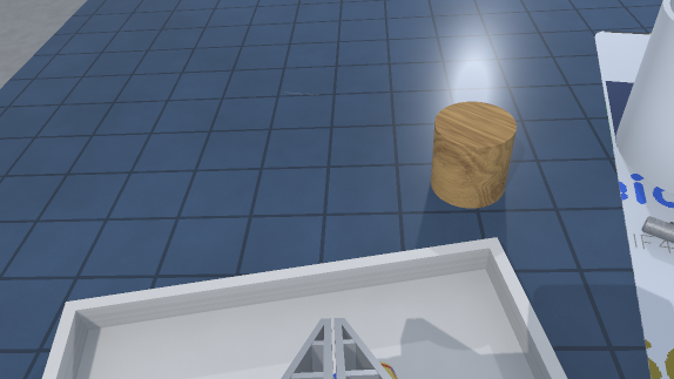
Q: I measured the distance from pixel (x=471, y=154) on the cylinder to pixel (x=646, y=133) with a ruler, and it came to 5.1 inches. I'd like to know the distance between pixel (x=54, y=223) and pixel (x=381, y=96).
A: 11.1 inches
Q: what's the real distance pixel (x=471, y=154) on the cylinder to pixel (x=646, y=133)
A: 5.1 inches
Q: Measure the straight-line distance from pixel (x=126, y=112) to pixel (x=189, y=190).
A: 5.6 inches
